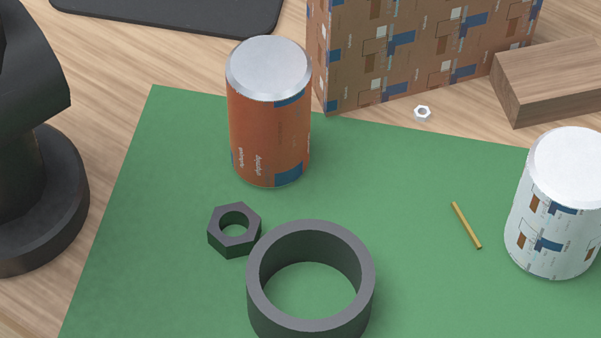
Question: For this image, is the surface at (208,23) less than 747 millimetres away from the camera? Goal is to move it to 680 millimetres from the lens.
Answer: No.

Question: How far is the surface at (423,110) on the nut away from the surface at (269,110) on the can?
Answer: Straight-line distance, the surface at (423,110) on the nut to the surface at (269,110) on the can: 189 millimetres.

